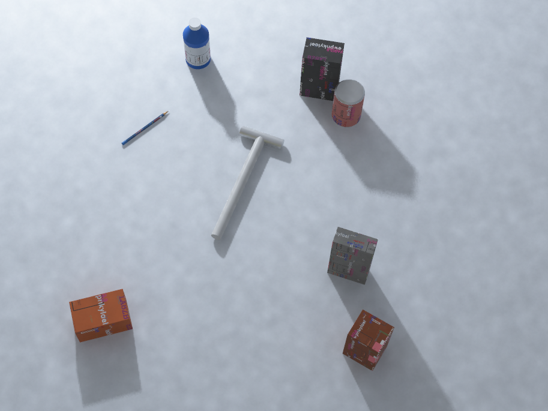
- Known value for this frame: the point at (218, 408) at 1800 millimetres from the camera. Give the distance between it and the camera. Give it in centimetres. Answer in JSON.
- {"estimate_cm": 180}
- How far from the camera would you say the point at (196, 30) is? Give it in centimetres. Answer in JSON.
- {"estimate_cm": 206}
